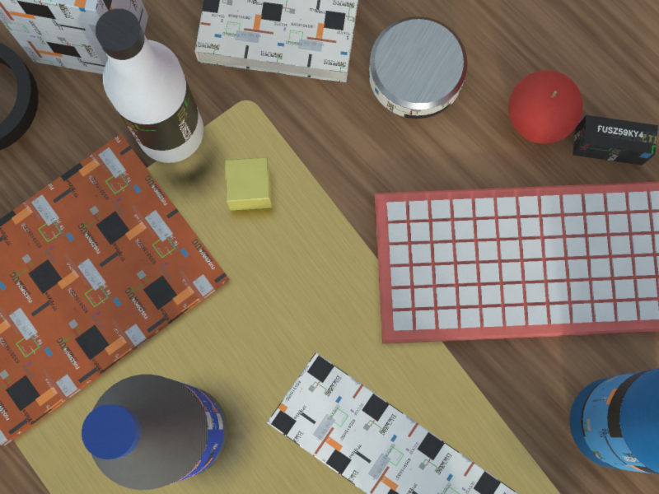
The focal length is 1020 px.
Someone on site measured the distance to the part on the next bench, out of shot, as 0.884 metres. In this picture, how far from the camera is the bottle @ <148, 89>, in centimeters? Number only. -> 74.2
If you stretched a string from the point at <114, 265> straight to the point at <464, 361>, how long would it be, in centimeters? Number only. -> 31.1
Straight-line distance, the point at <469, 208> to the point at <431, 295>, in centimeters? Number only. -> 8.3
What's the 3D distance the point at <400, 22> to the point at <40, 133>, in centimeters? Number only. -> 33.3
